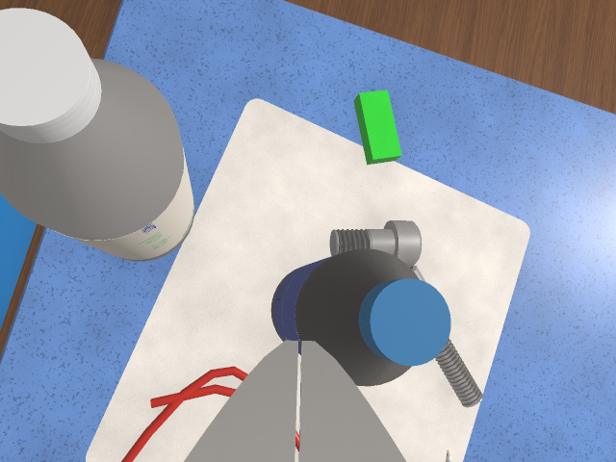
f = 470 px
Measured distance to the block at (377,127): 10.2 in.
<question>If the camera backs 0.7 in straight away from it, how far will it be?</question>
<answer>10.9 in</answer>
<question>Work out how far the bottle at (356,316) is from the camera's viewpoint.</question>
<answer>5.6 in</answer>
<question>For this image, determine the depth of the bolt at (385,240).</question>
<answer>9.5 in</answer>
